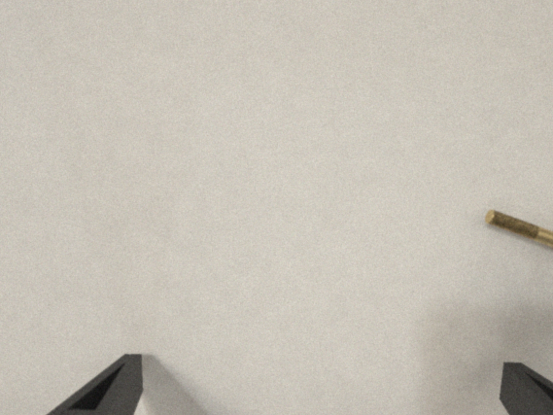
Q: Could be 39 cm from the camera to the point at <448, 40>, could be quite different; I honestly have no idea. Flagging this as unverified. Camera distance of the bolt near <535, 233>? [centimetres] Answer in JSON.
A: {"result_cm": 11}
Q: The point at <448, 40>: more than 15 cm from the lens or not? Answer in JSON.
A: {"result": false}
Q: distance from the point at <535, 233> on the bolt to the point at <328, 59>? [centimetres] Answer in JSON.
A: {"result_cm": 5}
